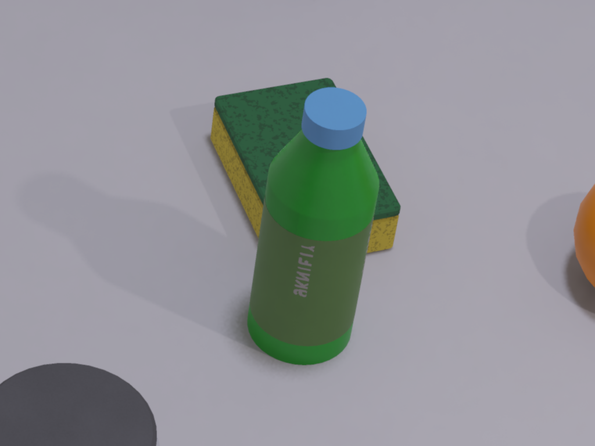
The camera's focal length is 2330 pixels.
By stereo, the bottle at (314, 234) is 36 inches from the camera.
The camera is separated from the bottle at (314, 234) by 36 inches.
